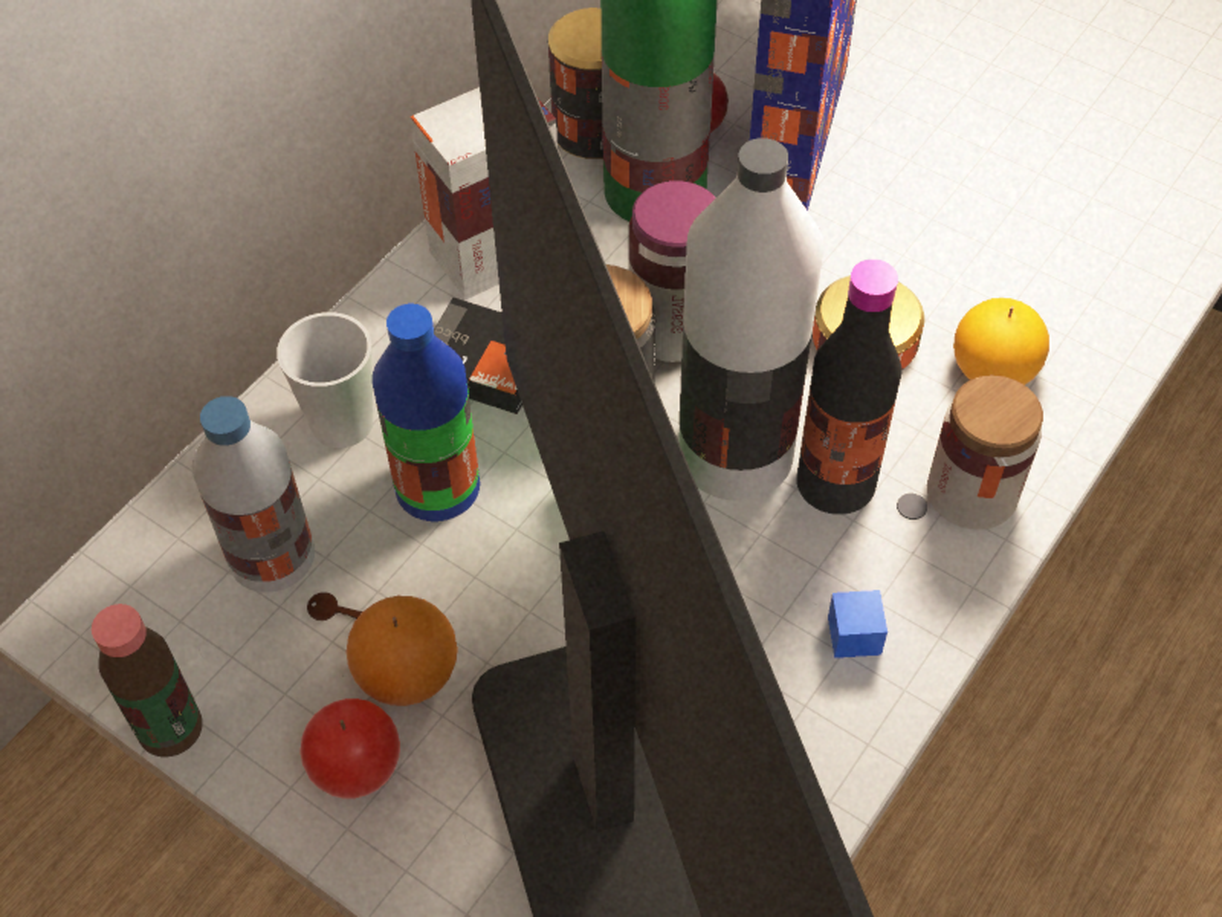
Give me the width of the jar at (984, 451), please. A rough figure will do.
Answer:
7 centimeters
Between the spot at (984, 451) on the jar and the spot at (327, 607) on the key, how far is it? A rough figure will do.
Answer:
47 centimeters
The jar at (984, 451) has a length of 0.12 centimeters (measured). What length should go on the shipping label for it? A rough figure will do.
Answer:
About 12 centimeters, going by the photo. Is 0.12 centimeters a typo?
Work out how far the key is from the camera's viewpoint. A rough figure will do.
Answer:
116 centimeters
